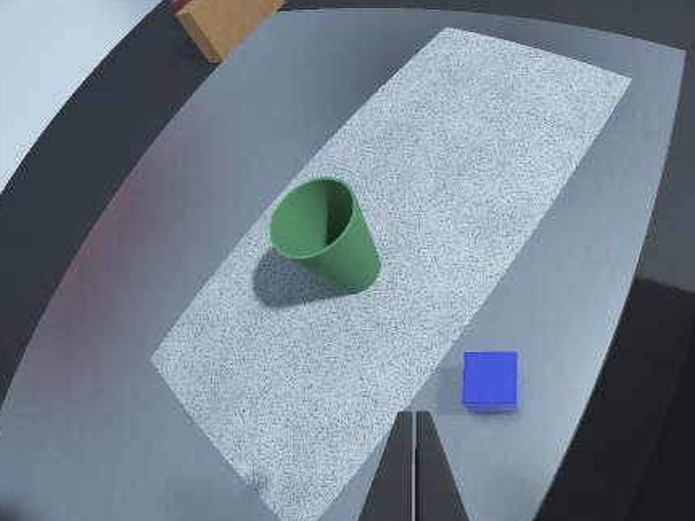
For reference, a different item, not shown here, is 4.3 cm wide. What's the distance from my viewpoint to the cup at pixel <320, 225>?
Around 47.9 cm.
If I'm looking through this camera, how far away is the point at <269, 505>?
Around 40.6 cm.
